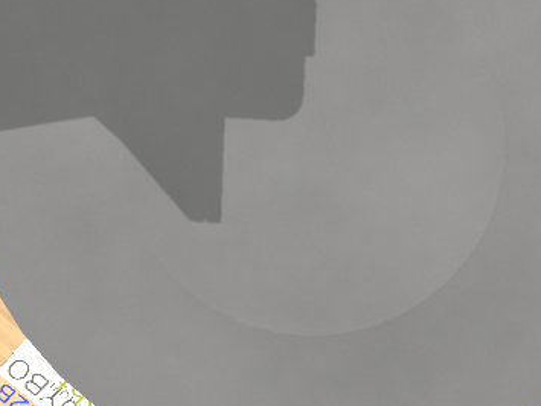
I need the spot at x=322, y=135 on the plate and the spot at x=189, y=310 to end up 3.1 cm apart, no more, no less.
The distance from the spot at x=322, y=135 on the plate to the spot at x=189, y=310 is 7.6 cm.
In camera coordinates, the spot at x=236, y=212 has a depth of 19.6 cm.
